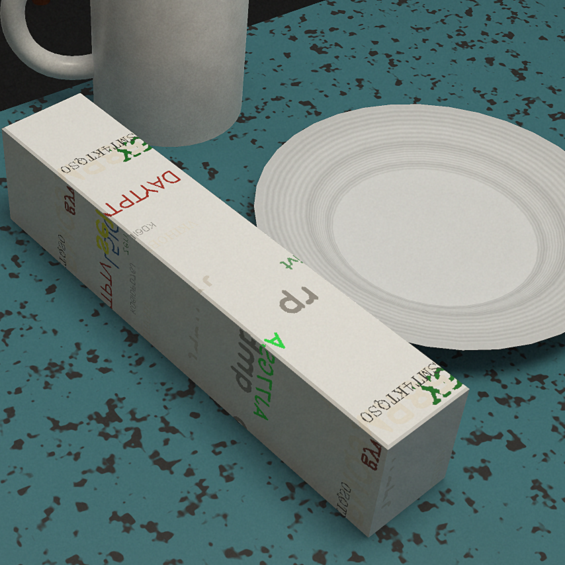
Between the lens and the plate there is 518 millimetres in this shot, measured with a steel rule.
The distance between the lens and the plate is 518 millimetres.
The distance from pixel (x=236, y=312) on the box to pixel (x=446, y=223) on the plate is 142 millimetres.
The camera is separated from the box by 414 millimetres.
